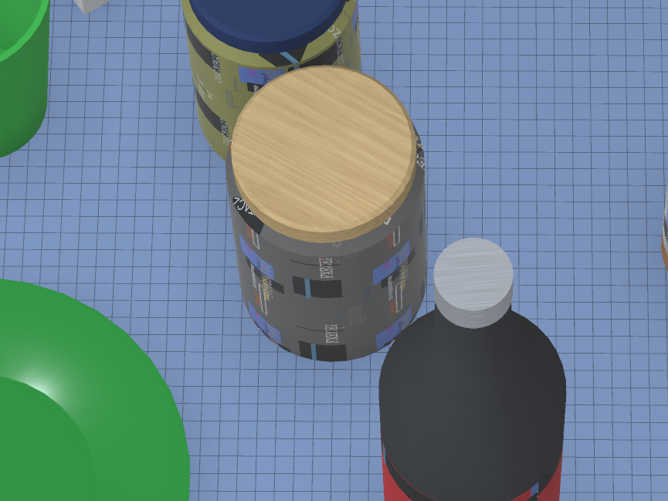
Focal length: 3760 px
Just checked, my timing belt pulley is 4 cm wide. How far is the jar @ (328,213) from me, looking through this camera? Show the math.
Real size ≈ 8.4 cm
Endpoints: (231, 217), (425, 209)
Size in the image = sqrt((425 - 231)^2 + (217 - 209)^2) = 194 px
Distance = focal length * real size / size in the image = 3760 * 8.4 / 194 = 162.8 cm
